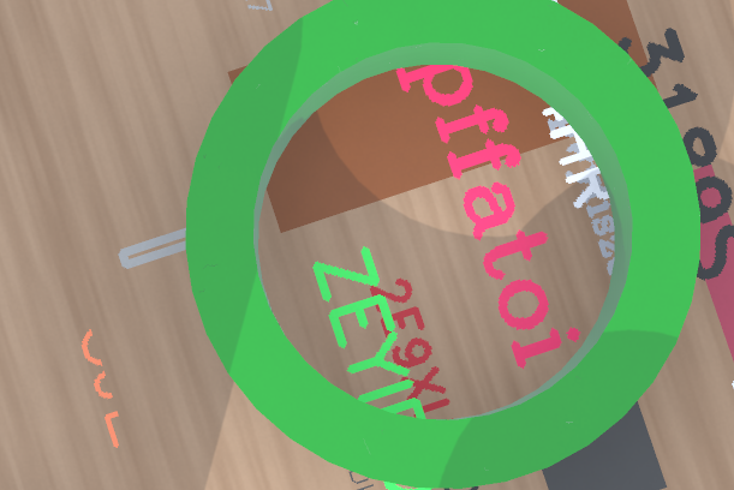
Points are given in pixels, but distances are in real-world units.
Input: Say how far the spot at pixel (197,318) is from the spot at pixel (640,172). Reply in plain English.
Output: It's about 9.8 cm.
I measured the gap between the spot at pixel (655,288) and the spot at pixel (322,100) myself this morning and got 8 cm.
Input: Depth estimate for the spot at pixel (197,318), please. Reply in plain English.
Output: 40.2 cm.
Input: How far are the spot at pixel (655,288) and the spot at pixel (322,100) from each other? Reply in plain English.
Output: Straight line: 8 cm.
